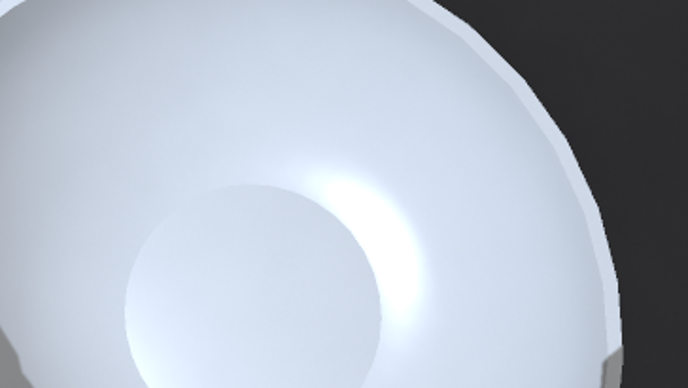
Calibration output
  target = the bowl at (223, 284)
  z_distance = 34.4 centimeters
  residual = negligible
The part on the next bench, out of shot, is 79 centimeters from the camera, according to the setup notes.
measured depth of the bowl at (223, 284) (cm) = 34.4
